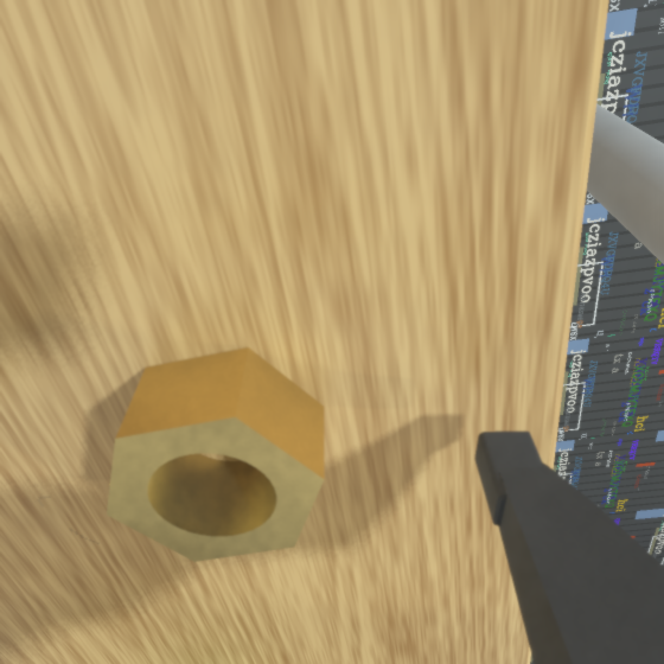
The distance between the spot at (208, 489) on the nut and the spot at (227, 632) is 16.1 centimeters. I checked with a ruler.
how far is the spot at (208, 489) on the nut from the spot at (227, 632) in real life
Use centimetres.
16.1 centimeters.
